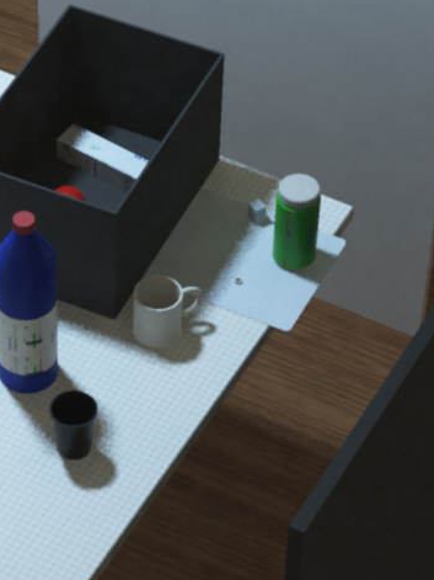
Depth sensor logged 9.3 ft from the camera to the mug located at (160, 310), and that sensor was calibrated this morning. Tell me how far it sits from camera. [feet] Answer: 9.3 ft
